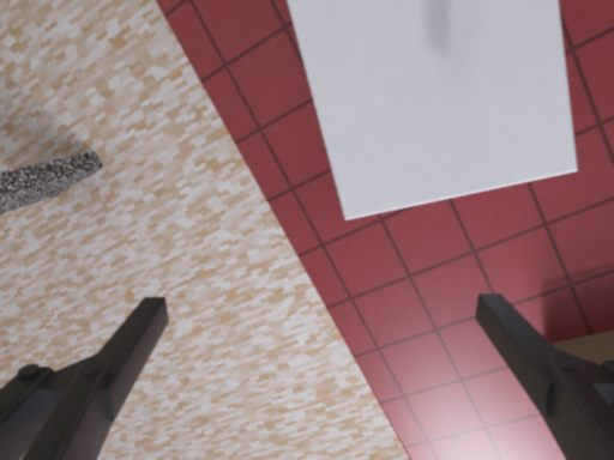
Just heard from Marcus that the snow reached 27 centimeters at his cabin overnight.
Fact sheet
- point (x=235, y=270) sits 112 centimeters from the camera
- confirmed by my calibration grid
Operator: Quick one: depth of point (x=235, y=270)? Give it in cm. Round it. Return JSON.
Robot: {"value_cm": 112}
